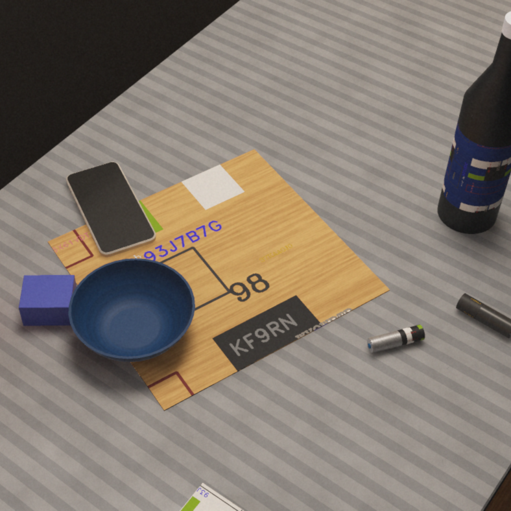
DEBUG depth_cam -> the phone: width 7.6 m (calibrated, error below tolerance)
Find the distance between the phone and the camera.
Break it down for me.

7.6 m can't be right, so I'll go by the picture.
Physical size ≈ 7.6 cm
Endpoints: (84, 221), (136, 196)
Apparent size = √((136 - 84)² + (221 - 196)²) = 58 px
Focal length ≈ 970 px
Distance = focal length × physical size / apparent size = 970 × 7.6 / 58 = 127.1 cm
